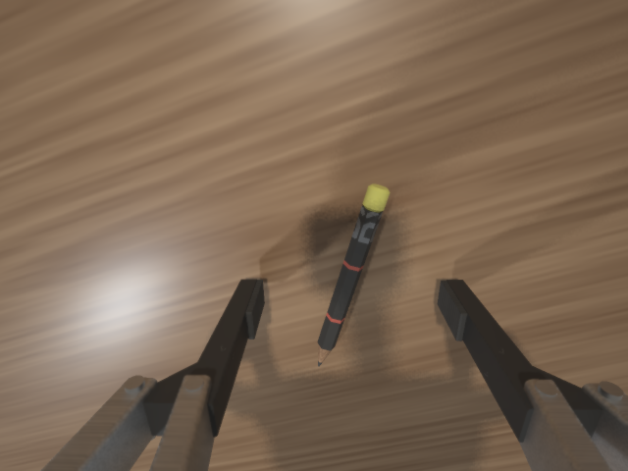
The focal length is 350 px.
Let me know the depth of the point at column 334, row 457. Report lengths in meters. 0.188 meters
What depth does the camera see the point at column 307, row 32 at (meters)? 0.111 meters
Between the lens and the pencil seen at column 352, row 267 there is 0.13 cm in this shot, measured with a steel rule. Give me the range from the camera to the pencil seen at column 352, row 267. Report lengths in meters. I think there's been a mix-up: it looks like 0.134 meters, not 0.13 cm.
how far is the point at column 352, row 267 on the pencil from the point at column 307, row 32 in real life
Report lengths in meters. 0.083 meters
